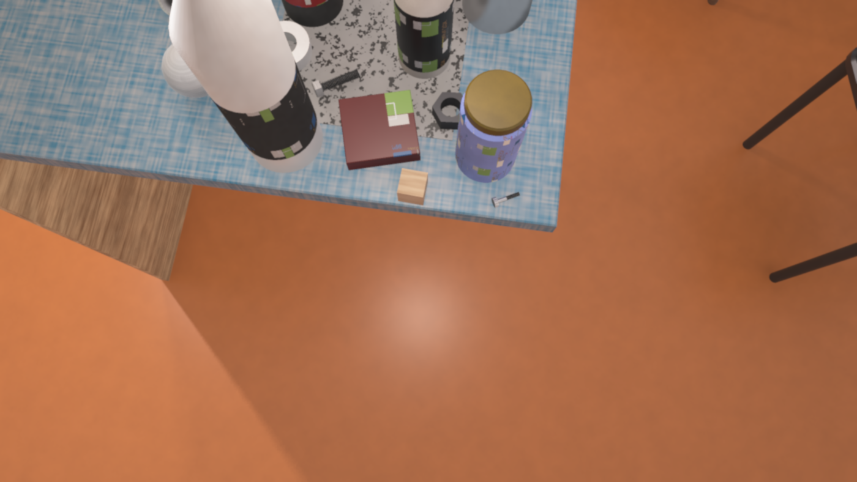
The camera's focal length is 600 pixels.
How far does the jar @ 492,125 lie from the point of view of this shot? 57.4 cm
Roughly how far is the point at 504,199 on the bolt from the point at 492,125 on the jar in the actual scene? 14.1 cm
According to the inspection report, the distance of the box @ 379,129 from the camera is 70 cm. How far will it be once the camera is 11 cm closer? 59 cm
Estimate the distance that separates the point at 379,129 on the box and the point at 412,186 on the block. 8.2 cm
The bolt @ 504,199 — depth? 69.6 cm
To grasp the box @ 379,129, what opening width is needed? 8.4 cm
